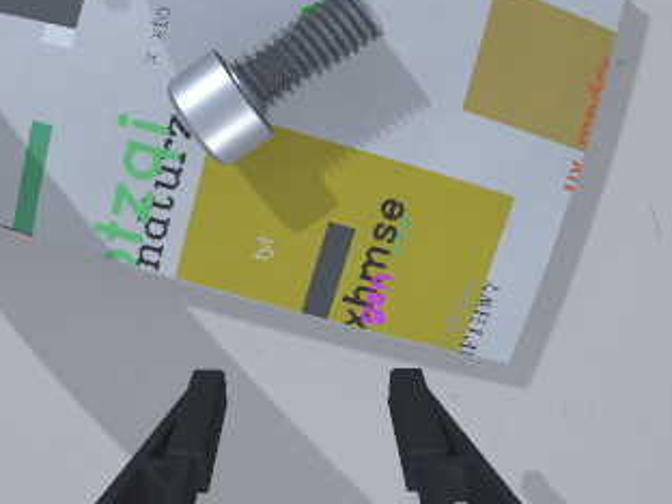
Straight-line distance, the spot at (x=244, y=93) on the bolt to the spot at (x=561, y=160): 8.8 cm.
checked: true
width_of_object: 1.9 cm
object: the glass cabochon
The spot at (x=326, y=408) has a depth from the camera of 19.3 cm.
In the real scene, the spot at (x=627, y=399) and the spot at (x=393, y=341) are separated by 9.3 cm, point to point.
